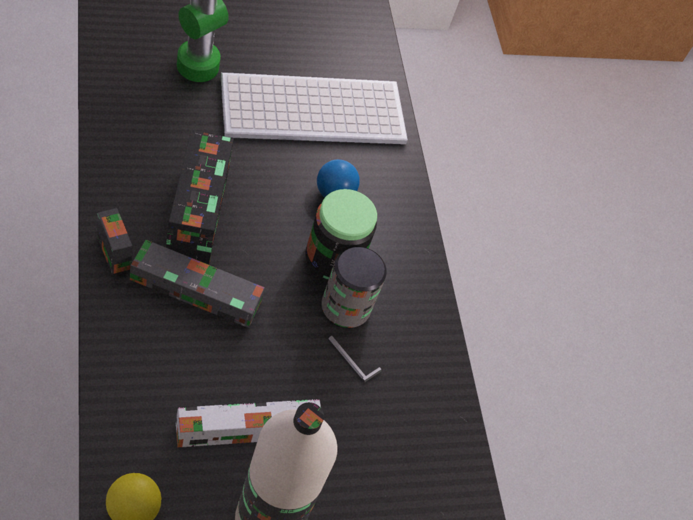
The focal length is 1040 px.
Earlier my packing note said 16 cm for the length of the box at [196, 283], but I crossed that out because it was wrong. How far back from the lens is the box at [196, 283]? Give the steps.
Real span ~ 18.7 cm
Edges: (134, 258), (257, 308)
Span in the image = sqrt((257 - 134)**2 + (308 - 258)**2) = 133 px
Depth = focal length * real span / span in the image = 1040 * 18.7 / 133 = 146.2 cm
